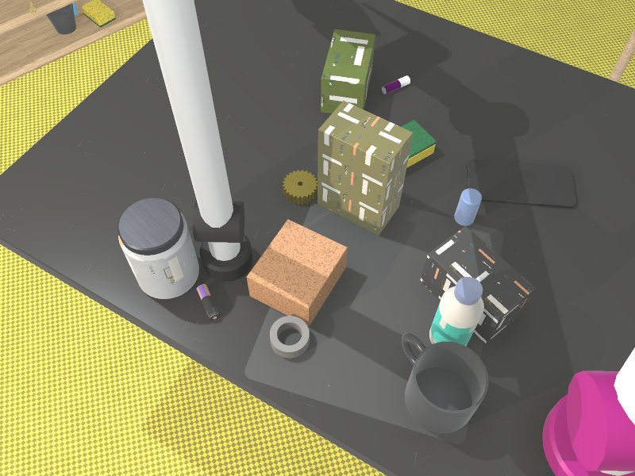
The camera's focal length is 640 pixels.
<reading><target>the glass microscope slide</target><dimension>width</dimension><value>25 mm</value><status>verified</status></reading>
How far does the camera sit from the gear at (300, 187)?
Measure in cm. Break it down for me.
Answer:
Real size ≈ 5.0 cm
Edges: (282, 187), (317, 187)
Size in pixels = 317 − 282 = 35 px
Distance = focal length × real size / size in pixels = 640 × 5.0 / 35 = 91.4 cm
